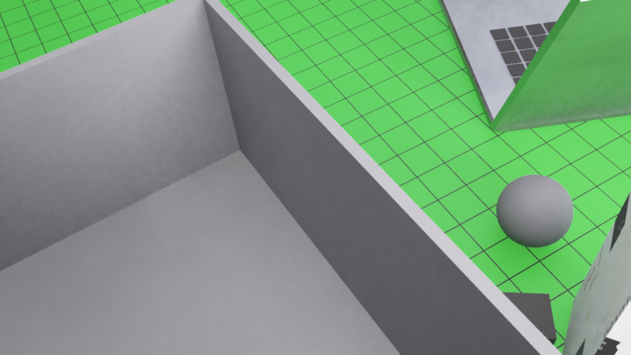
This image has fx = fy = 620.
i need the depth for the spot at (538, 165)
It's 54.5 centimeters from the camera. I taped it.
54.5 centimeters
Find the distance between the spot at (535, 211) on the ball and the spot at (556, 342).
about 9.4 centimeters
